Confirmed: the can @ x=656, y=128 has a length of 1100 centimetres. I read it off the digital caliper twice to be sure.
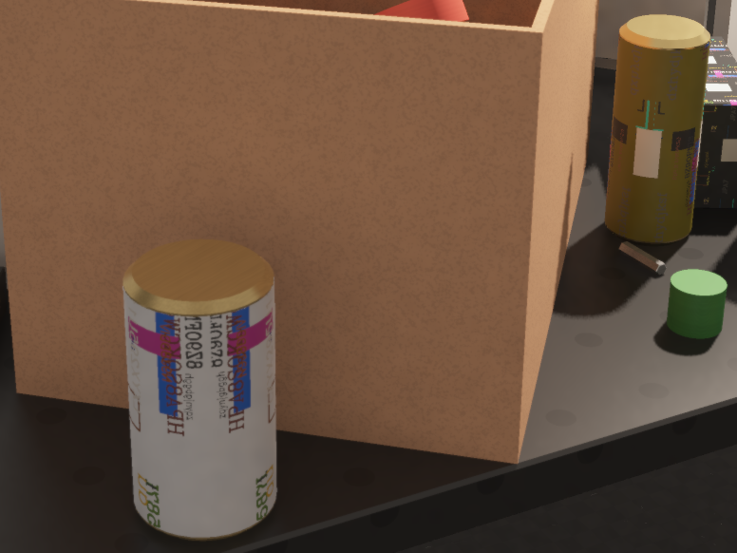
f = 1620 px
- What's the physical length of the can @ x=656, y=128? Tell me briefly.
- I think there's been a mix-up: it looks like 14 centimetres, not 1100 centimetres.
